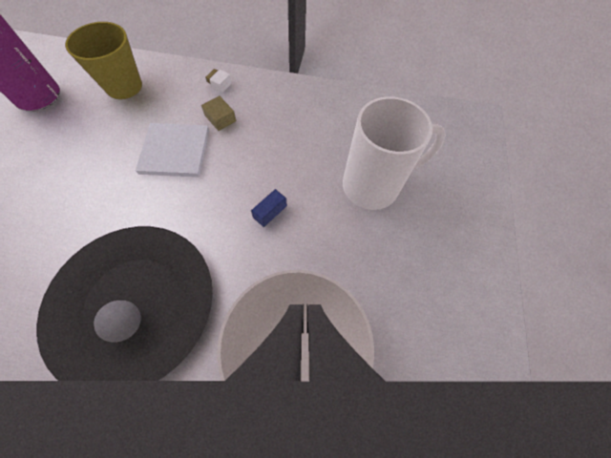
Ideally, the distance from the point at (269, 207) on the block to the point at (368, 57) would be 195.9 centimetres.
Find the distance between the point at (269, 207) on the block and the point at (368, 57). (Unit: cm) 178.6
